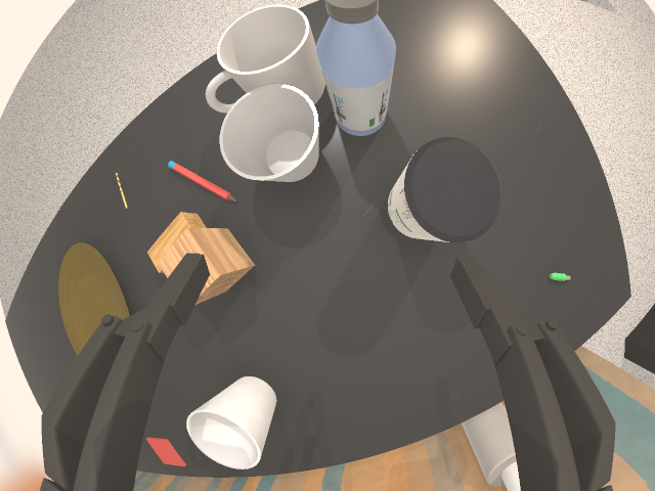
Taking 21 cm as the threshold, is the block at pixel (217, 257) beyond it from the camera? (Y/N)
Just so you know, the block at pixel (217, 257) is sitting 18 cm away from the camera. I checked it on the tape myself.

N

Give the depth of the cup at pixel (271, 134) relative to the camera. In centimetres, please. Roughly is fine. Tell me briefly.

The depth is 21 cm.

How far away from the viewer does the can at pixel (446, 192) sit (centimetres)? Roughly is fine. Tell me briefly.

Depth: 11 cm.

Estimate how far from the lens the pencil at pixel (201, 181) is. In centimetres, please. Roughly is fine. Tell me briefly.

22 cm.

